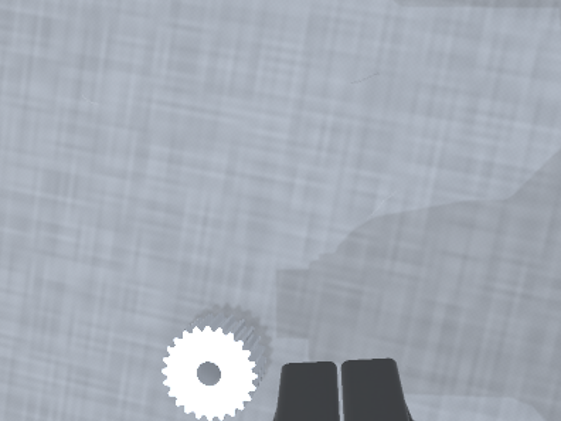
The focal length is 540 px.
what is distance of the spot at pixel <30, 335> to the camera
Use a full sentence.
Measured from the camera, the spot at pixel <30, 335> is 16.5 centimeters away.
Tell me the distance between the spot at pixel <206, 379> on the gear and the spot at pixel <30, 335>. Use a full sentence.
The direct distance between the spot at pixel <206, 379> on the gear and the spot at pixel <30, 335> works out to 5.6 centimeters.
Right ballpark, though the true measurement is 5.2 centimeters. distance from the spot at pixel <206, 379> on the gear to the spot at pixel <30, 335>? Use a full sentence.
The 3D distance between the spot at pixel <206, 379> on the gear and the spot at pixel <30, 335> comes to 5.2 centimeters.
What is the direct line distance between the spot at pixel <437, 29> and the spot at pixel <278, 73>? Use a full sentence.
The straight-line distance between the spot at pixel <437, 29> and the spot at pixel <278, 73> is 3.8 centimeters.
